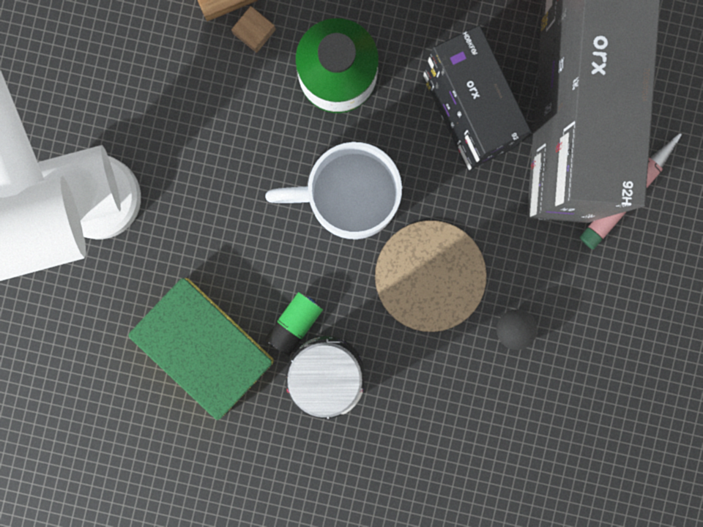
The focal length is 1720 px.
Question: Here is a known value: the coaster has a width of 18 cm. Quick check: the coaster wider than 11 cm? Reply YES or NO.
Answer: YES.

